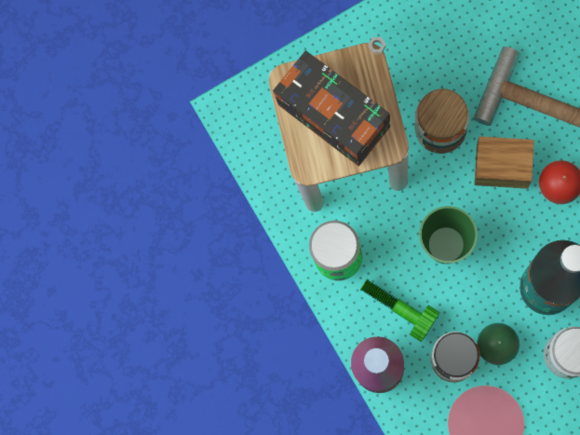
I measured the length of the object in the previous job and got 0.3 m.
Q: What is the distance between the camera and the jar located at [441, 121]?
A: 1.77 m
